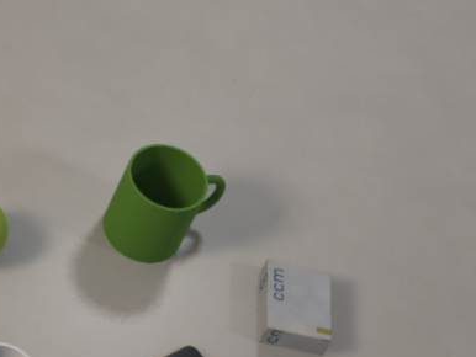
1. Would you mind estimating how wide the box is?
approximately 7 cm
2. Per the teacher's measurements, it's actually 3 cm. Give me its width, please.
3 cm
